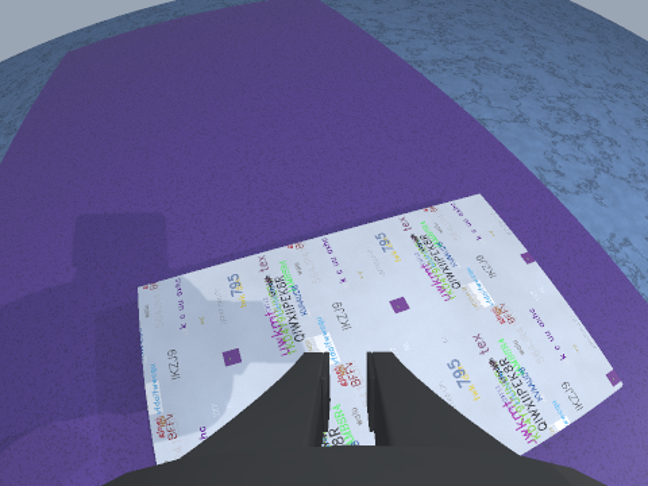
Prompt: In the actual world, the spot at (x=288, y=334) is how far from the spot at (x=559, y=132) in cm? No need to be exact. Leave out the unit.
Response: 182

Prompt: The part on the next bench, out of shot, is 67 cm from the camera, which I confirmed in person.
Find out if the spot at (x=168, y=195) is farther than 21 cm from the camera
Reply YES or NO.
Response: YES

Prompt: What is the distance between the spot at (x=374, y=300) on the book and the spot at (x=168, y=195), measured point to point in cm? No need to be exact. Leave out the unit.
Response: 21

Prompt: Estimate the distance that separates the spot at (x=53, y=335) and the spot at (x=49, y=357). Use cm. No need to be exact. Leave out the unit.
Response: 2

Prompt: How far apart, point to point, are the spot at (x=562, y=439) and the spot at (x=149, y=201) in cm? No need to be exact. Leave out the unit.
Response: 35

